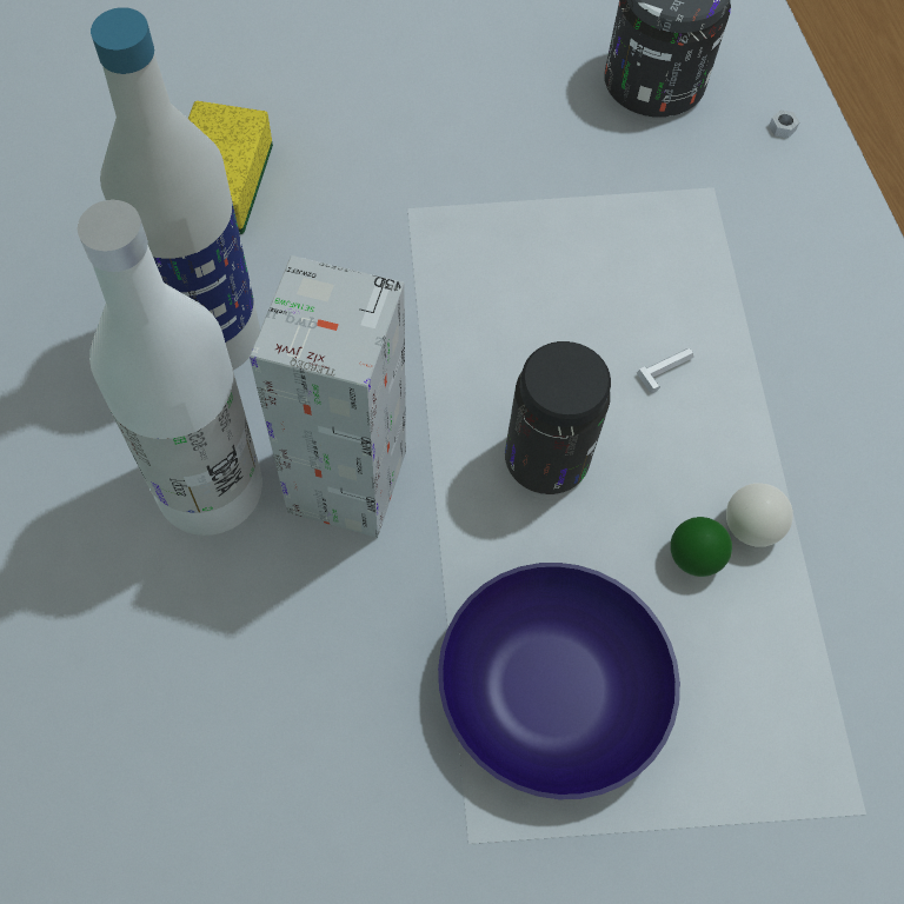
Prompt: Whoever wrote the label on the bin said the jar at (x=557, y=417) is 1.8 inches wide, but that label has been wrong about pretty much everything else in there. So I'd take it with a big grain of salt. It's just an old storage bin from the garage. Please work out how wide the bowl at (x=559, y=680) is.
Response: 5.9 inches

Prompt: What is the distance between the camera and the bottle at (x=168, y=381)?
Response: 24.5 inches

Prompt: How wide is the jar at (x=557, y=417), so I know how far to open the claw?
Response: 2.3 inches

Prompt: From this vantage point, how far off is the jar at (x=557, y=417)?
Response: 27.7 inches

